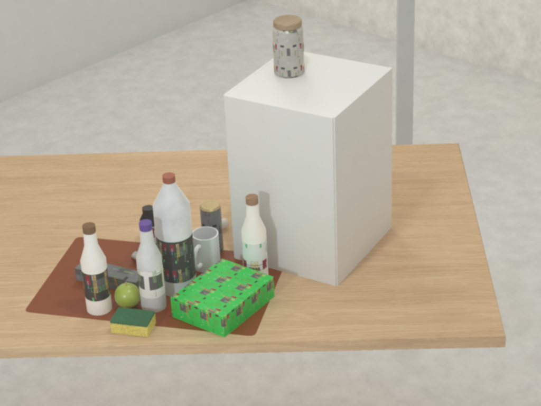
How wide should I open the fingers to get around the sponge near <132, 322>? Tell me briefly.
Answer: It measures about 0.06 meters.
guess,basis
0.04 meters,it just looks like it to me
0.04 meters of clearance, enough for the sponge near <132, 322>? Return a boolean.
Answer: false
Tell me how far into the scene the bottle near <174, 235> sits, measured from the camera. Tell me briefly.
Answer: It's 2.96 meters away.
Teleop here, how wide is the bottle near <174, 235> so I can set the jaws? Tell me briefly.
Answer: roughly 0.08 meters
